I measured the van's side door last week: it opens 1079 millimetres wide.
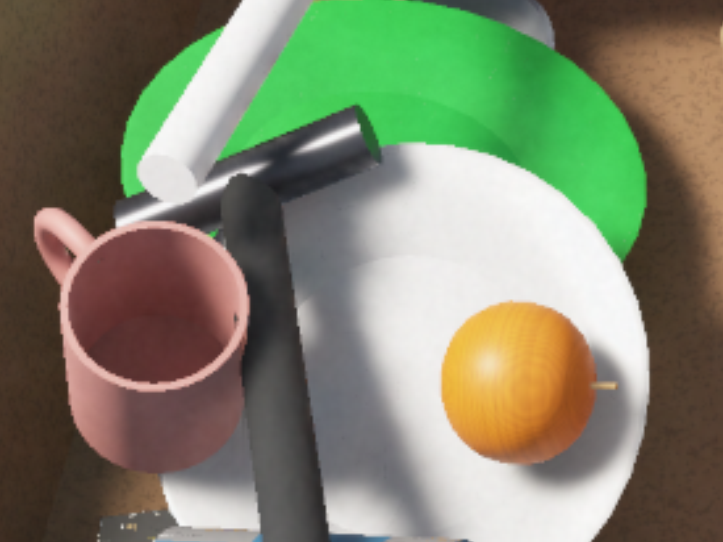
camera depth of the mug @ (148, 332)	1061 millimetres
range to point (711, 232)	1185 millimetres
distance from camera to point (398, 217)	1066 millimetres
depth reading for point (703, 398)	1141 millimetres
